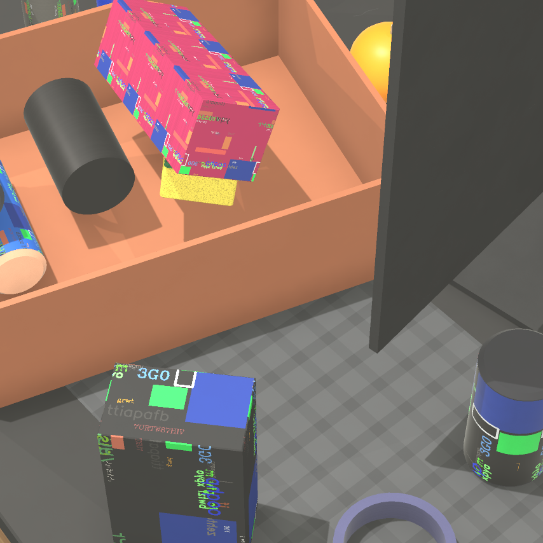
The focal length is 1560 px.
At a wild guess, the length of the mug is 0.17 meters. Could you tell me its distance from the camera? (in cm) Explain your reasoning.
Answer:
Real span ≈ 12.4 cm
Edges: (47, 83), (109, 209)
Span in pixels = √((109 - 47)² + (209 - 83)²) = 140 px
Depth = focal length × real span / span in pixels = 1560 × 12.4 / 140 = 138.2 cm
